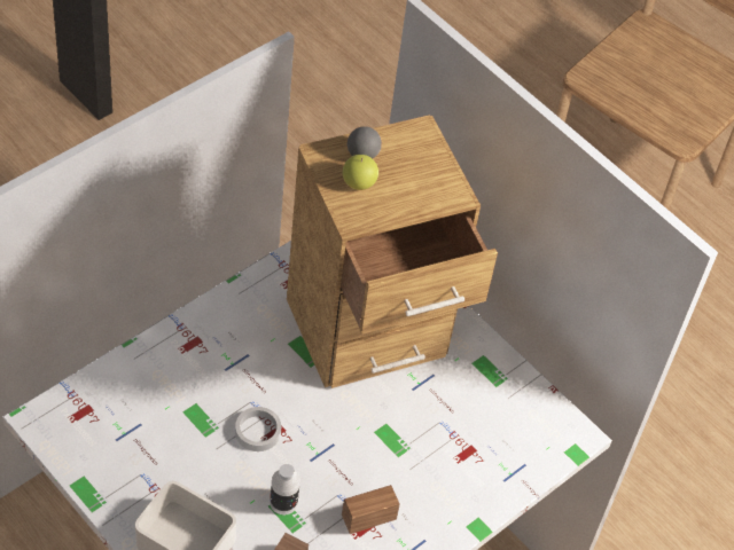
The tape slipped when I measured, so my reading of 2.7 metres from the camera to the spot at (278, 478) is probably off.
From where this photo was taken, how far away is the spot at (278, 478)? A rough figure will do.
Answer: Relative to the camera, the spot at (278, 478) sits at a depth of 3.2 metres.
